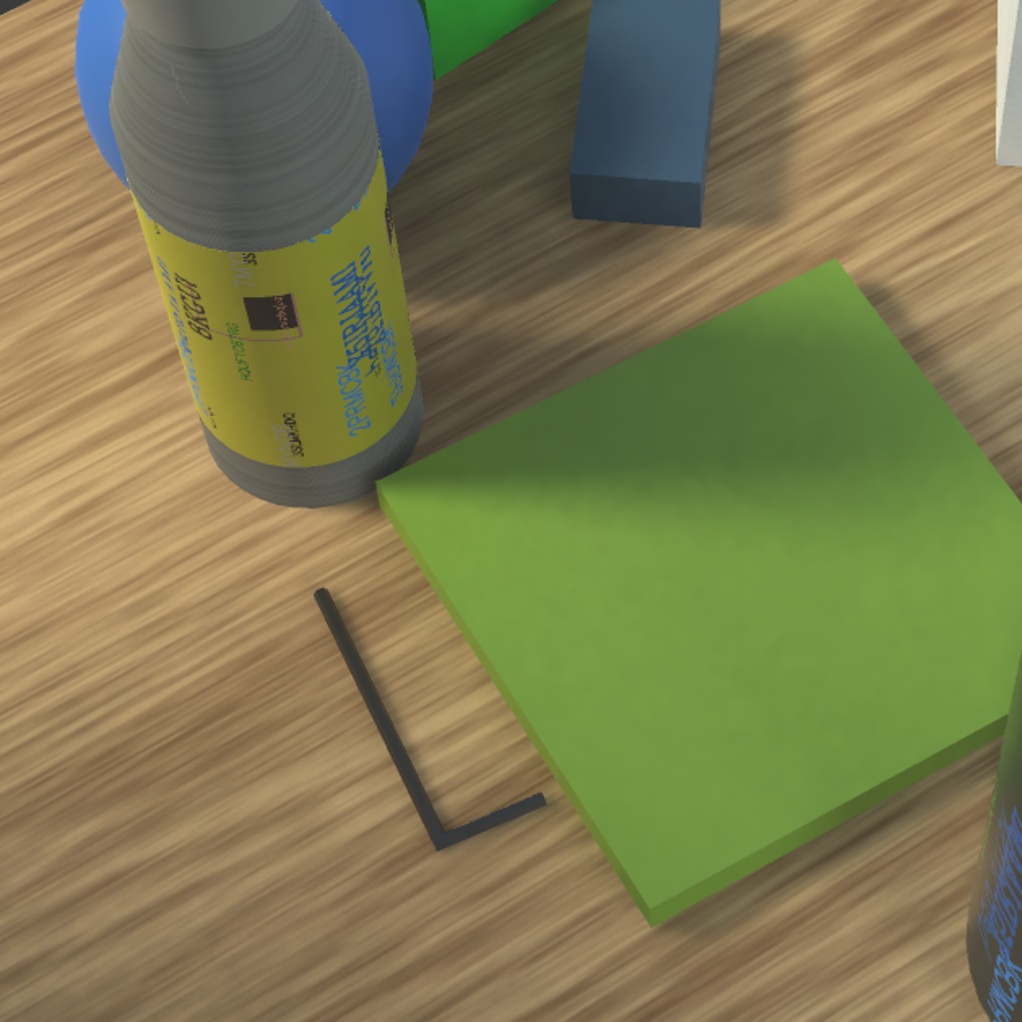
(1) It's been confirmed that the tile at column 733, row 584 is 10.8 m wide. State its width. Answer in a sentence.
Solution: About 10.8 centimeters, going by the photo. Is 10.8 m a typo?
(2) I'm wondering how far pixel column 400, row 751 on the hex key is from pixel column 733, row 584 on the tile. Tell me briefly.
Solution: Just about 7.2 centimeters.
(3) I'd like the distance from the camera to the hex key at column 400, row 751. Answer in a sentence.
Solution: I'd estimate 52 centimeters.
